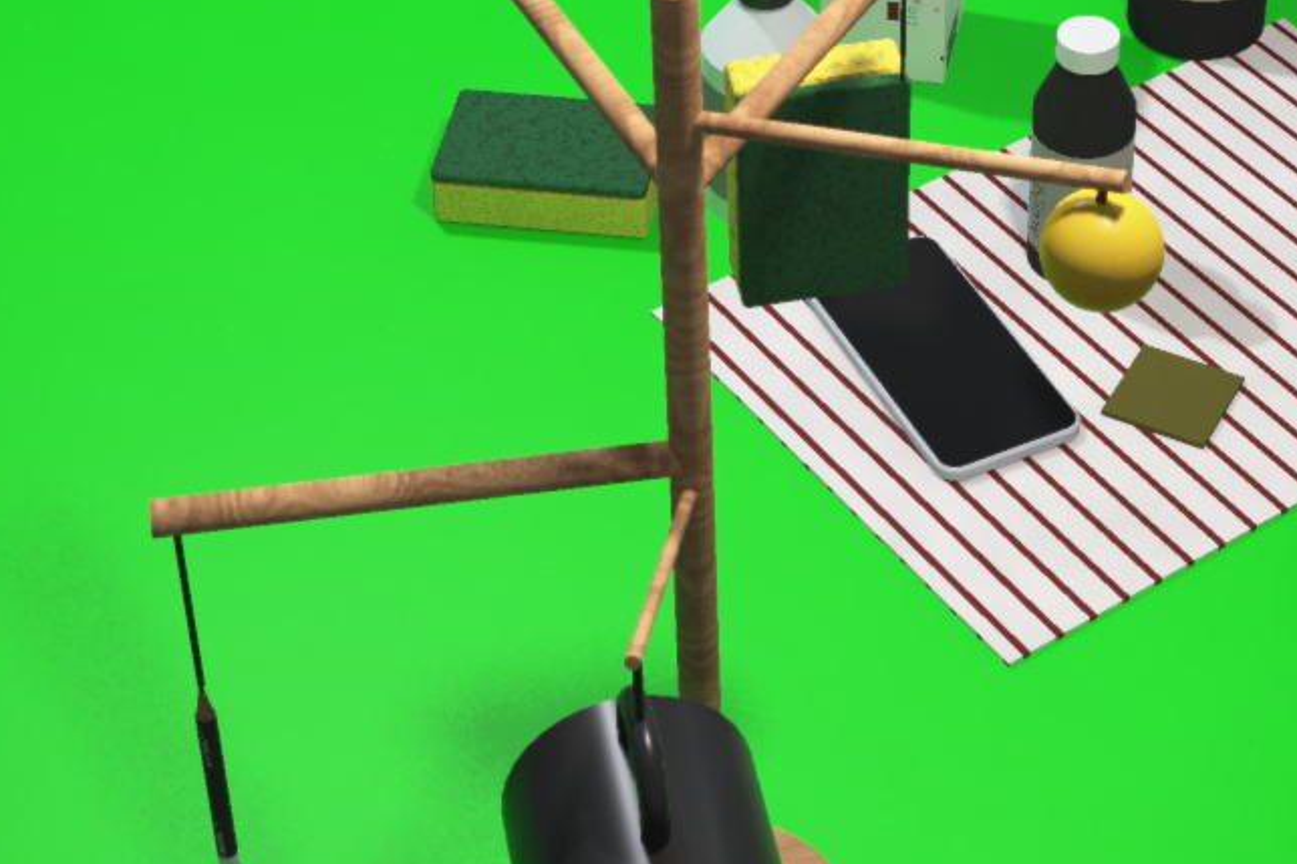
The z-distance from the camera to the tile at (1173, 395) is 163.2 centimetres.
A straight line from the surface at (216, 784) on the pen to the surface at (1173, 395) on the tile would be 55 centimetres long.
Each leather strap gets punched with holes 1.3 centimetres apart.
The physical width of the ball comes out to 3.8 centimetres.
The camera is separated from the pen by 125 centimetres.
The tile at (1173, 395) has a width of 5.2 centimetres.
